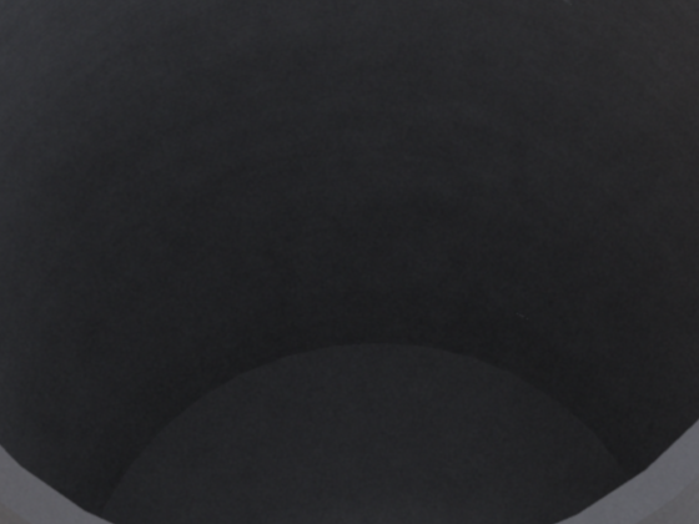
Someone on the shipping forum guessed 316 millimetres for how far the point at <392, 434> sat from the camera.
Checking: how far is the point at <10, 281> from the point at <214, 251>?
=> 39 millimetres
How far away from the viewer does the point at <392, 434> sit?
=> 251 millimetres
